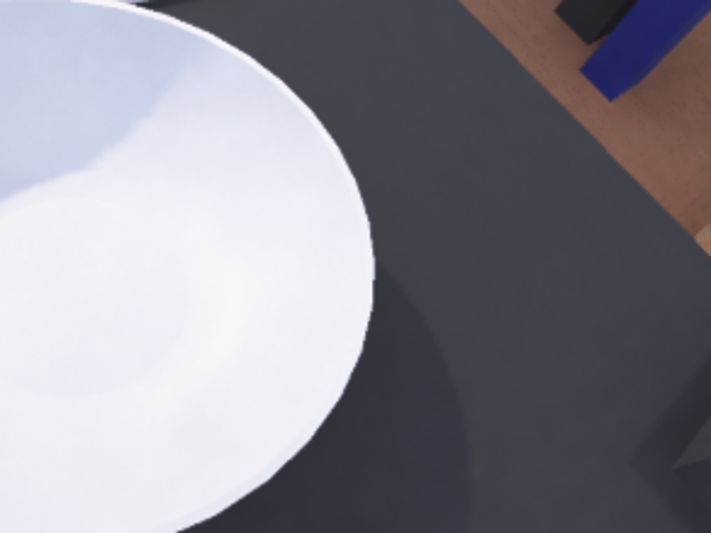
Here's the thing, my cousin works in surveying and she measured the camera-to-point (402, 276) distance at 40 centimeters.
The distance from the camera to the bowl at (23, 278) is 32 centimeters.
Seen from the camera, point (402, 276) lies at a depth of 40 centimeters.
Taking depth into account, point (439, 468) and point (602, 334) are 14.7 centimeters apart.
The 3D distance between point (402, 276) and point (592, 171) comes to 18.7 centimeters.
